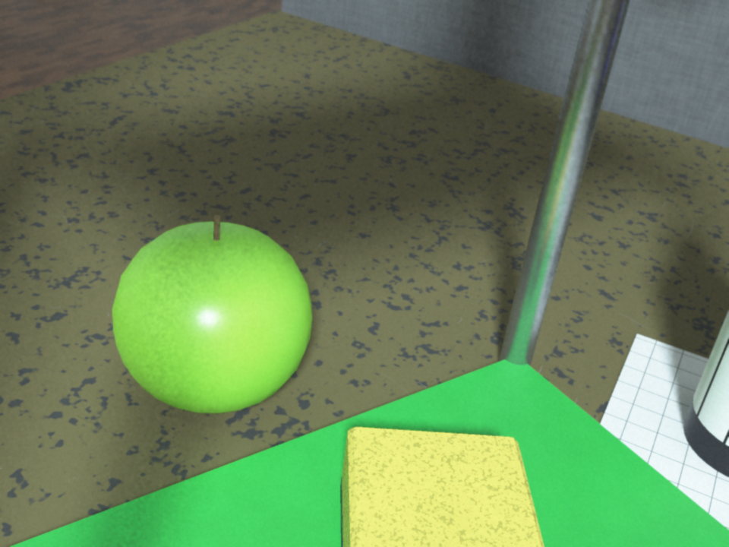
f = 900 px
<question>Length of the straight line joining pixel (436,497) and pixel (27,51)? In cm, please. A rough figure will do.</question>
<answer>261</answer>
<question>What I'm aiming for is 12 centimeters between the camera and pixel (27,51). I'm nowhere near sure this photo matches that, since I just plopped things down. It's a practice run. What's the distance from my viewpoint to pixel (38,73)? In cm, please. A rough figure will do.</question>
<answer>248</answer>
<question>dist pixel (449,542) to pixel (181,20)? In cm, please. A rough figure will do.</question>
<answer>294</answer>
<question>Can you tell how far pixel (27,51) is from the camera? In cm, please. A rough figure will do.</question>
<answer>260</answer>
